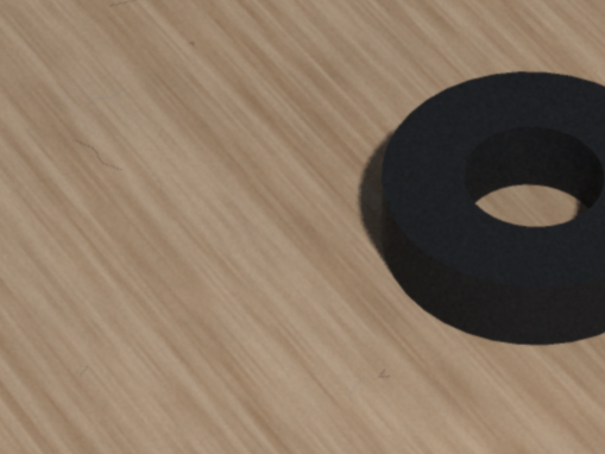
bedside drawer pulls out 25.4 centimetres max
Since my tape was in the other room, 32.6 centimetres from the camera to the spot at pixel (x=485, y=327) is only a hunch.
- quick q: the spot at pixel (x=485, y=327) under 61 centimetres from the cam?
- Nope
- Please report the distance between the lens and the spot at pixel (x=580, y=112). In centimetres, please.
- Roughly 75.8 centimetres.
